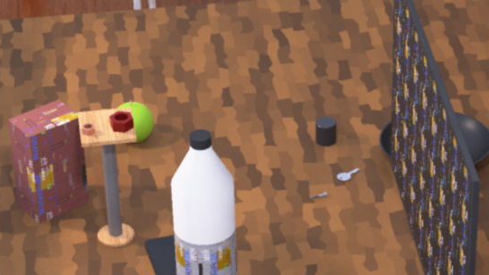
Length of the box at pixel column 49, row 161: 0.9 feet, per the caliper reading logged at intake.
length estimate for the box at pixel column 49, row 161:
0.9 feet
